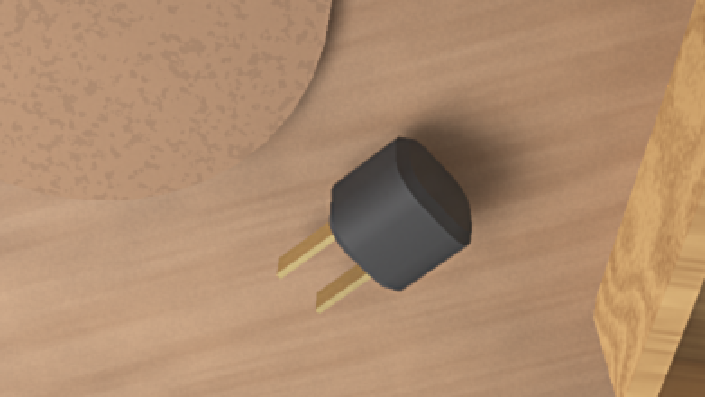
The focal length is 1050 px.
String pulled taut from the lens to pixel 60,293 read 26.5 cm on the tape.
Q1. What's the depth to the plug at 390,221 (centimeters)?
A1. 22.2

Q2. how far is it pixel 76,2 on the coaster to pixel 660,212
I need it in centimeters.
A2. 13.2

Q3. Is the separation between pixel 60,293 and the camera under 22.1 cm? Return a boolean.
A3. False

